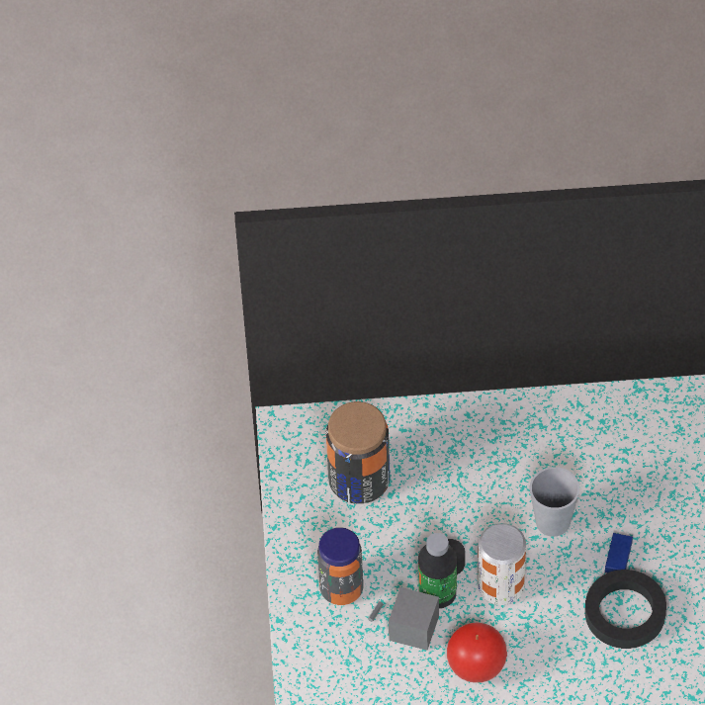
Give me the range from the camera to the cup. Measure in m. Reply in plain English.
Looks like 4.83 m.
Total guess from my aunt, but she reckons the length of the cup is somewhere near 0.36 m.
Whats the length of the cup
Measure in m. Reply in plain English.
Estimated 0.1 m.
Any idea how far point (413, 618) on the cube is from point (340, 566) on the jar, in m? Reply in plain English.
About 0.13 m.
